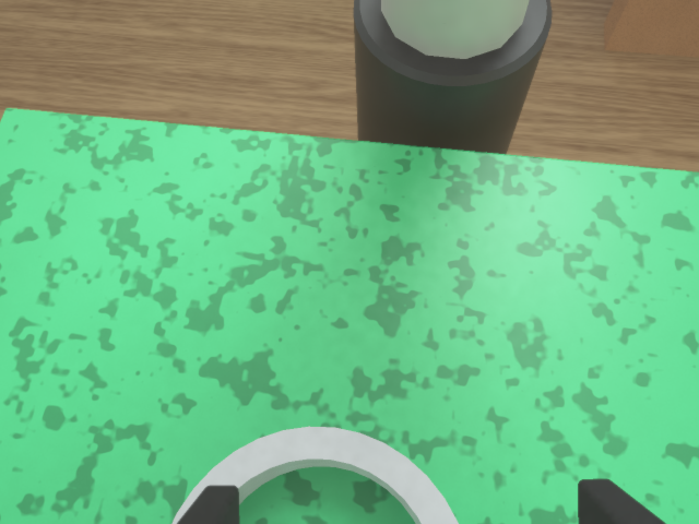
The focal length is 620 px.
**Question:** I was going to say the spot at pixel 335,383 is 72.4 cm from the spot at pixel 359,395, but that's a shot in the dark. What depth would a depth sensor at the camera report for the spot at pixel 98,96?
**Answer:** 143 cm

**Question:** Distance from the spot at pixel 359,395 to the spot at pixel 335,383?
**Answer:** 1 cm

